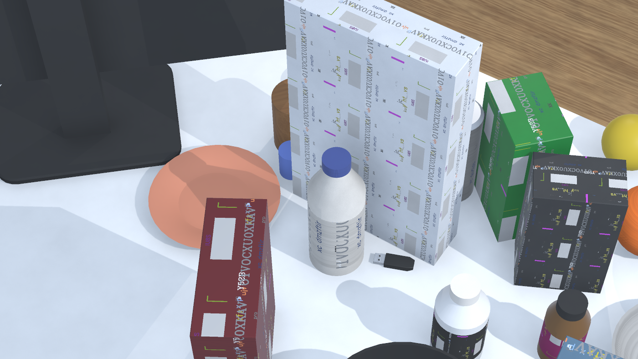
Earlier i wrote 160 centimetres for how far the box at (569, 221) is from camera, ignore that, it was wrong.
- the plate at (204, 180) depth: 137.5 centimetres
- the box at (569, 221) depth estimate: 118.2 centimetres
